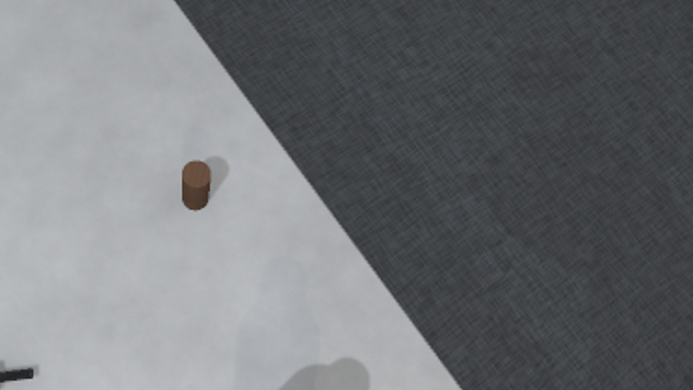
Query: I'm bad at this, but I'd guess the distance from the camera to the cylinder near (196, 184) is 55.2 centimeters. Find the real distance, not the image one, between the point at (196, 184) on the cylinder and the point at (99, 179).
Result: 9.3 centimeters
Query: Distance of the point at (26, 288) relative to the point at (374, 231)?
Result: 114.7 centimeters
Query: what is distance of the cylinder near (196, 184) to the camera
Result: 50.9 centimeters
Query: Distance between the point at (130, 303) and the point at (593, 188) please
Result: 147 centimeters
